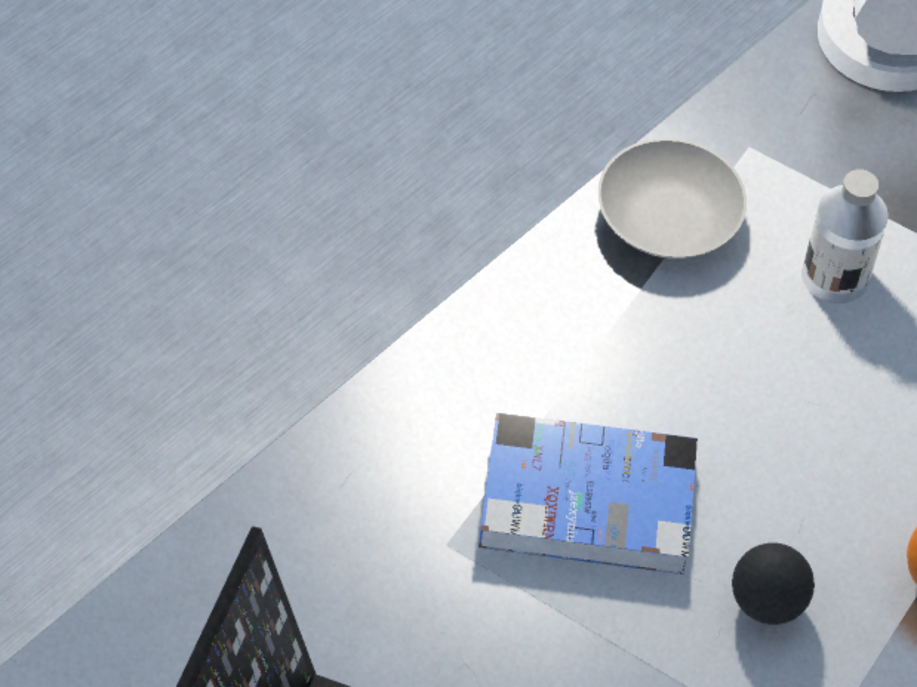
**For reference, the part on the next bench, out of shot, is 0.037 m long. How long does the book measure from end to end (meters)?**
0.17

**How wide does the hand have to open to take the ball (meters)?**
0.07

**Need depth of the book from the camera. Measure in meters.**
2.37

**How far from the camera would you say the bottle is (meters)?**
2.45

